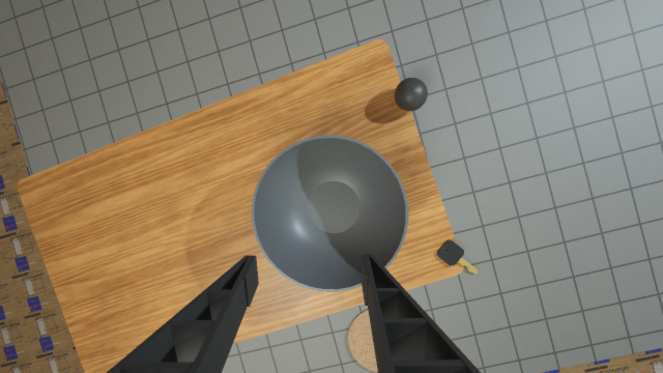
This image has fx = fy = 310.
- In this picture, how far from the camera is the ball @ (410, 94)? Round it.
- 36 centimetres
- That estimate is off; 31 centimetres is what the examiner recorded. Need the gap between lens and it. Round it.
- 31 centimetres
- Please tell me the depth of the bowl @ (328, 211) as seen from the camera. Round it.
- 35 centimetres
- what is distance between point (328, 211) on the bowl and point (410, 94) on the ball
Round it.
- 15 centimetres
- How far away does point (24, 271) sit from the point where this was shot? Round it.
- 123 centimetres
